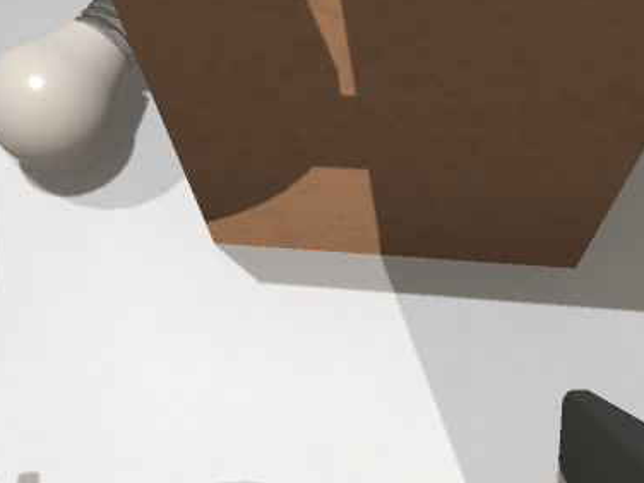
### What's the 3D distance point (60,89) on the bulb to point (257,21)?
Measured point to point, point (60,89) on the bulb and point (257,21) are 2.8 inches apart.

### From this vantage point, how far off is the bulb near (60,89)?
The bulb near (60,89) has a depth from the camera of 6.3 inches.

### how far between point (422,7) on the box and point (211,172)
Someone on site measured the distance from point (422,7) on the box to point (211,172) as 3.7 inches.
From point (422,7) on the box to point (211,172) it is 3.7 inches.

